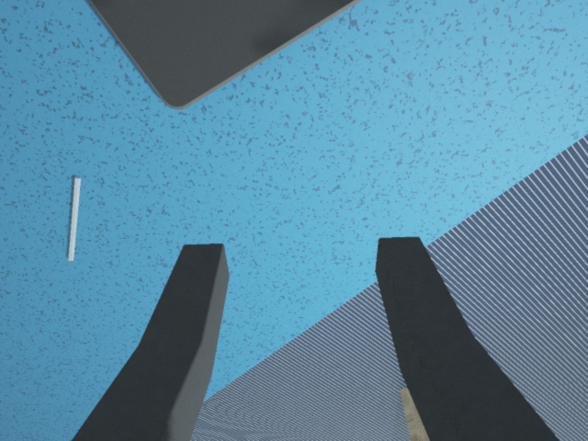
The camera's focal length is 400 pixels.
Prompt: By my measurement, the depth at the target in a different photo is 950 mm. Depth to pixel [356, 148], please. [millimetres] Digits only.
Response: 223

